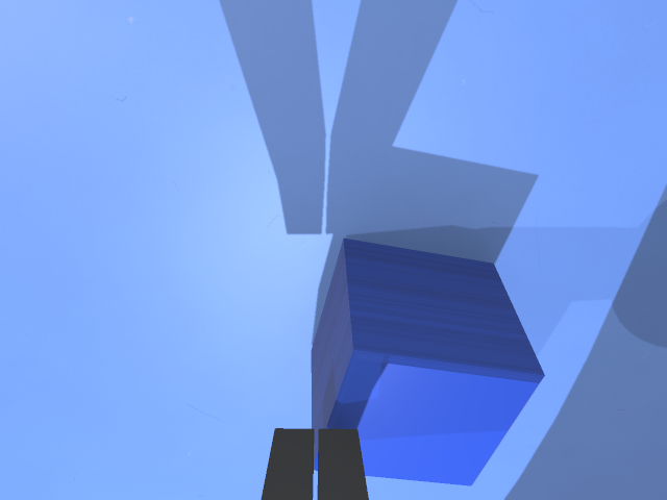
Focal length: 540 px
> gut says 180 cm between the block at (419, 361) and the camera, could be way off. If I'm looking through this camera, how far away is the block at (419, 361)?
About 13 cm.
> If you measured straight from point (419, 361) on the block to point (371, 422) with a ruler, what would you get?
About 2 cm.
